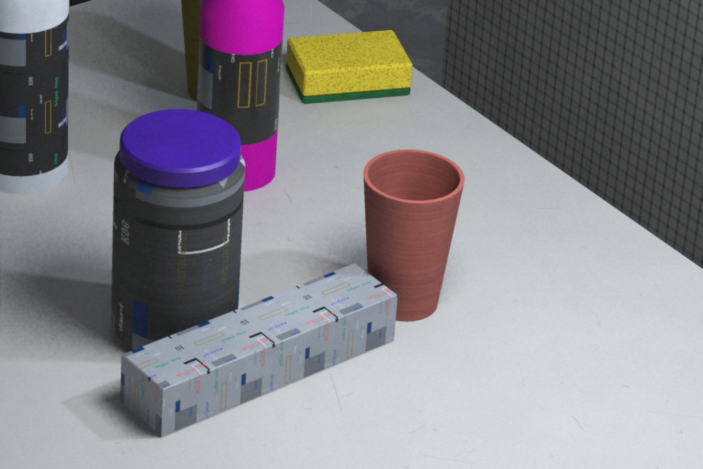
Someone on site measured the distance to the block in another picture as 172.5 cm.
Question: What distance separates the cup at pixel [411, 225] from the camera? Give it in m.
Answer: Approx. 1.91 metres

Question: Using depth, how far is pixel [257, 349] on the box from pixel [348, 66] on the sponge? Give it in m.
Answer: Approx. 0.4 metres

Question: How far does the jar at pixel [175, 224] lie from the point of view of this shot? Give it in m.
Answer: Approx. 1.84 metres

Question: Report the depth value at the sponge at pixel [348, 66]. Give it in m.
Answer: Approx. 2.2 metres

